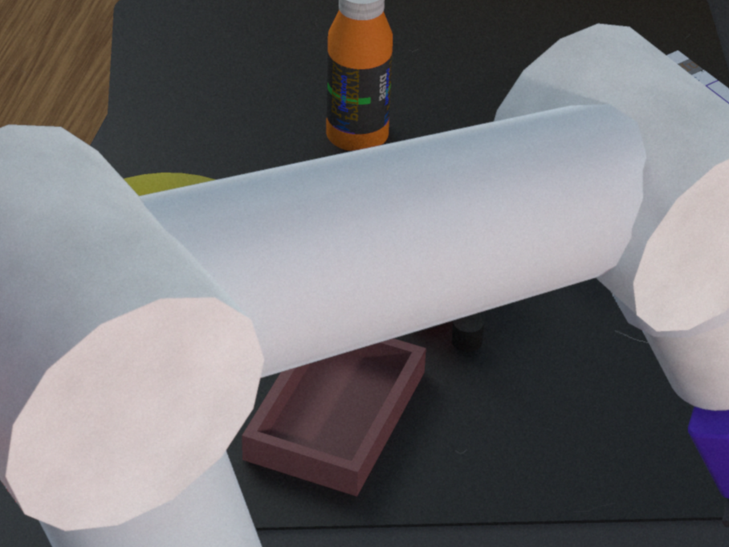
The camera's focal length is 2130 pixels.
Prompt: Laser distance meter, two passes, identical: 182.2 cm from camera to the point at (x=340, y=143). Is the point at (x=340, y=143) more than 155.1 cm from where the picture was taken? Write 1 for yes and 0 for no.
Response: 1

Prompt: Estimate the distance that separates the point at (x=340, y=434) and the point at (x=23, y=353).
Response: ~77.9 cm

